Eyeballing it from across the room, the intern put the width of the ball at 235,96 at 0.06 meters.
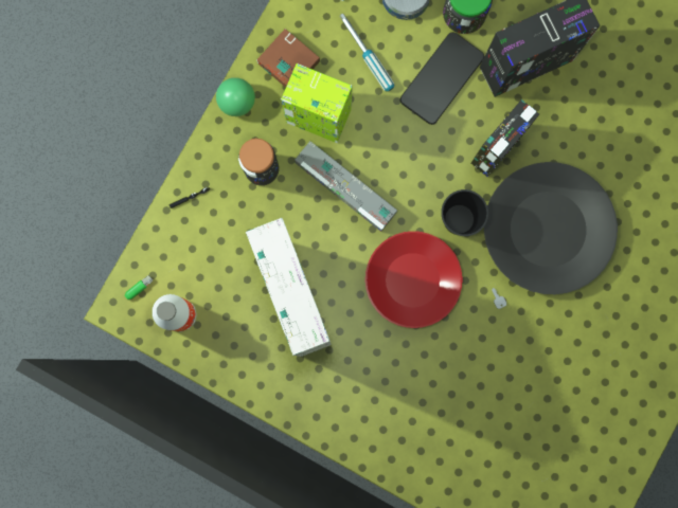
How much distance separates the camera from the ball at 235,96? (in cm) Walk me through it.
Actual size ≈ 6.4 cm
Edges: (216, 96), (254, 96)
Apparent size = 254 − 216 = 38 px
Focal length ≈ 1060 px
Distance from the camera = focal length × actual size / apparent size = 1060 × 6.4 / 38 = 178.5 cm
